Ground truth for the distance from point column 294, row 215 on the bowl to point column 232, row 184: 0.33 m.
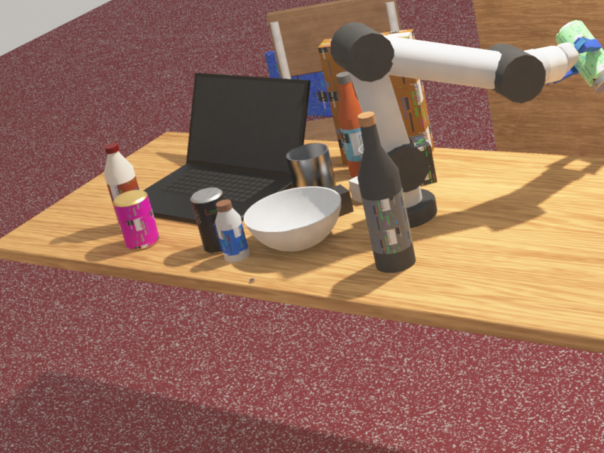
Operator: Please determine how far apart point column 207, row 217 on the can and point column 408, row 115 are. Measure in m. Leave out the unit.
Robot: 0.58
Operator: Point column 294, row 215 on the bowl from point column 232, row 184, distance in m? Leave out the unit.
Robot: 0.33
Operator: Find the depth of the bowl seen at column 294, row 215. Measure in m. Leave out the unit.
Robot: 2.85
